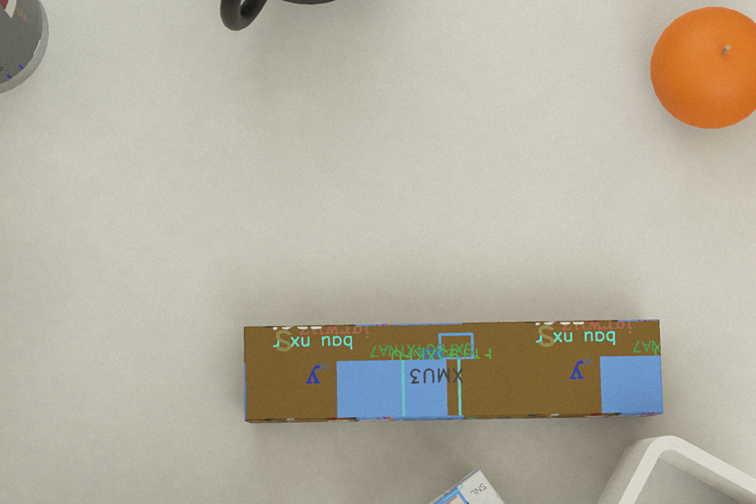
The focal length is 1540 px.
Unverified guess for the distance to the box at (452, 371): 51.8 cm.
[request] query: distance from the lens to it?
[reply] 75 cm
